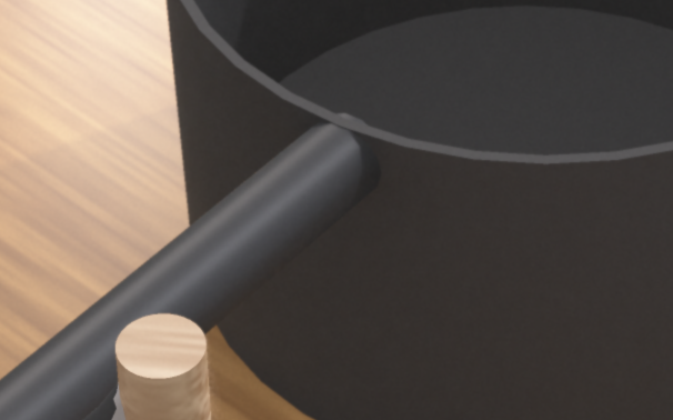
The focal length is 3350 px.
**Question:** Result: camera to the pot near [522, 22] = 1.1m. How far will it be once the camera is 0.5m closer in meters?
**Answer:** 0.6m.

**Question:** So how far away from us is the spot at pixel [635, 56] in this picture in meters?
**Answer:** 1.09m.

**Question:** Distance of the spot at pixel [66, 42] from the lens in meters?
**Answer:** 1.1m.

